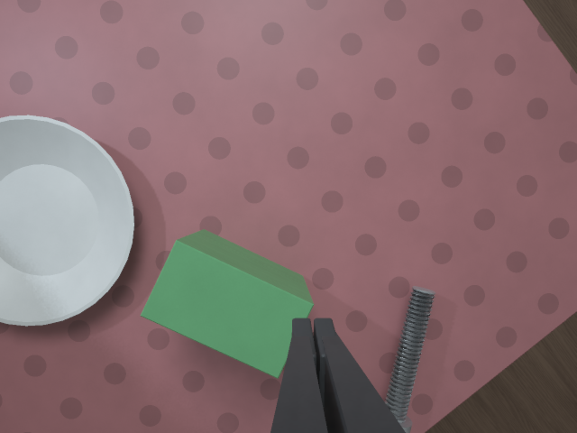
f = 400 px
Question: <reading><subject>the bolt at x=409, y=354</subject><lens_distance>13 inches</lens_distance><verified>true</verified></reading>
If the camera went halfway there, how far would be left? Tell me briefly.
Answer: That comes to 6.5 inches.

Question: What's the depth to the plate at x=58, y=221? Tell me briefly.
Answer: 13.2 inches from the camera.

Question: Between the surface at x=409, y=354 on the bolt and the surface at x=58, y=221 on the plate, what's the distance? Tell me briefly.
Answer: 12.2 inches

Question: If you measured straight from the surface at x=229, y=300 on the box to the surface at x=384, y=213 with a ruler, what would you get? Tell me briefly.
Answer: Straight line: 6.5 inches.

